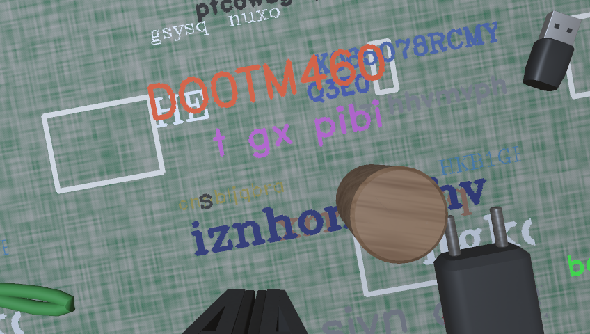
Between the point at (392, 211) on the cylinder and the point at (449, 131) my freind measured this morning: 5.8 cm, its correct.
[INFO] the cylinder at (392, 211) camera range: 10.7 cm
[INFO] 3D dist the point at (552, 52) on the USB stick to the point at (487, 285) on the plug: 8.4 cm
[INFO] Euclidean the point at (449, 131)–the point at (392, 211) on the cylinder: 5.8 cm
